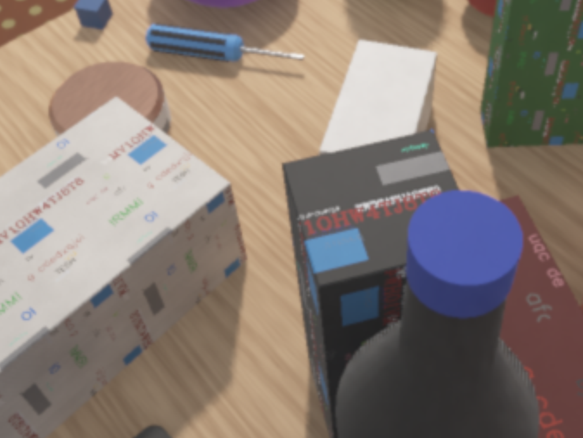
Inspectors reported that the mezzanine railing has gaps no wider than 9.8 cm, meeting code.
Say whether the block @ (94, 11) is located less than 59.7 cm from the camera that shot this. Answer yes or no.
No.
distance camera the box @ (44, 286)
Approx. 47.1 cm.
